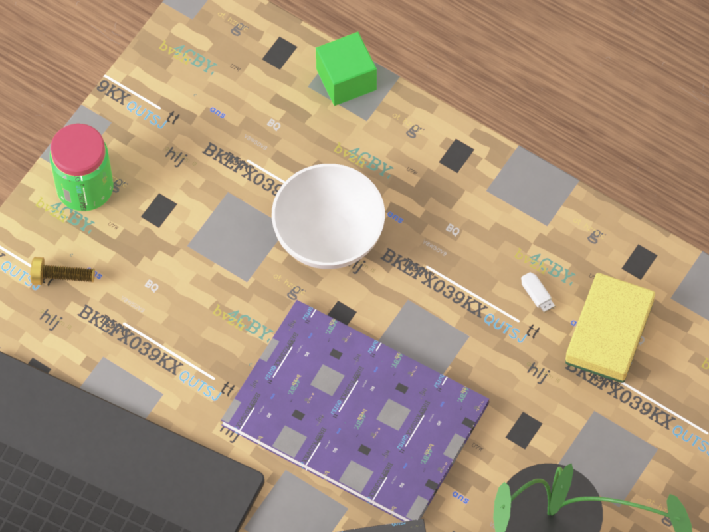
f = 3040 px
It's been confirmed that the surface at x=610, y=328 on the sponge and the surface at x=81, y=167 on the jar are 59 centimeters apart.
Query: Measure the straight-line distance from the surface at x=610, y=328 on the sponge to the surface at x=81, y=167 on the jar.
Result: The answer is 59 centimeters.
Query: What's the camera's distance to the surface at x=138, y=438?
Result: That's 321 centimeters.
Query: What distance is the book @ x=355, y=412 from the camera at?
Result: The depth is 322 centimeters.
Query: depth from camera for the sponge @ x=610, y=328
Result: It's 324 centimeters away.
